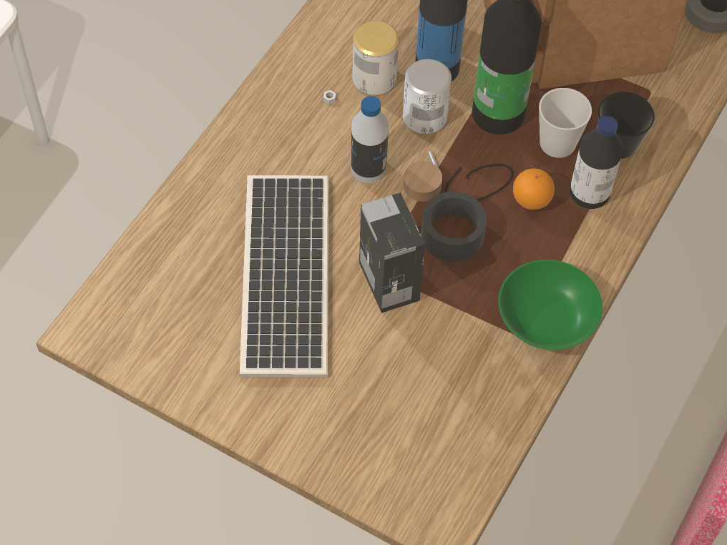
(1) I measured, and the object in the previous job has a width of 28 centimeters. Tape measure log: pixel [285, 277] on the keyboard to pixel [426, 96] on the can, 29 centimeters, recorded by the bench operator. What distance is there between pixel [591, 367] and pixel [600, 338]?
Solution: About 6 centimeters
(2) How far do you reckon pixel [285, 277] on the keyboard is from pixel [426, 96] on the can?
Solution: 29 centimeters
